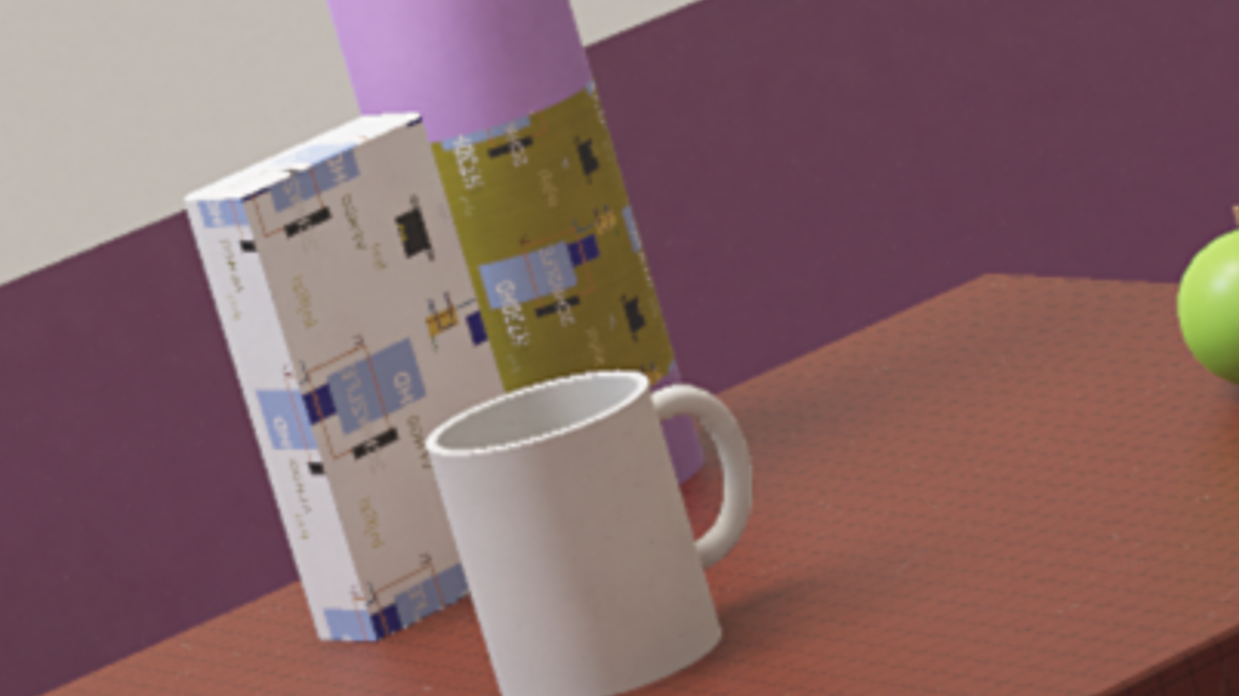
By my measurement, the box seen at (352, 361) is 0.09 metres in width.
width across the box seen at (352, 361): 0.09 metres
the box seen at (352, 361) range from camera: 2.17 metres
